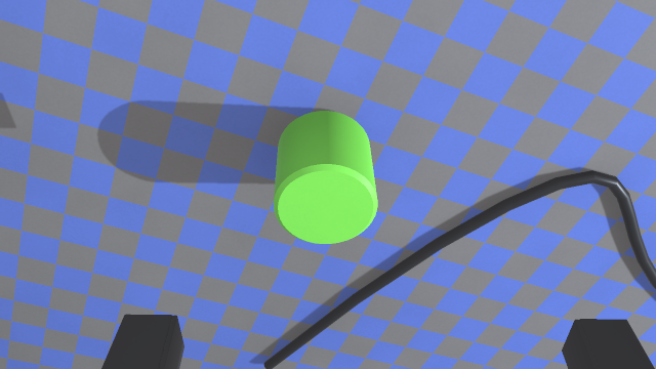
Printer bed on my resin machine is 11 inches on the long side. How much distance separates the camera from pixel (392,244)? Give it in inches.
Maybe 8 inches.

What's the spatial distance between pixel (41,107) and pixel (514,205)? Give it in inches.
It comes to 6 inches.

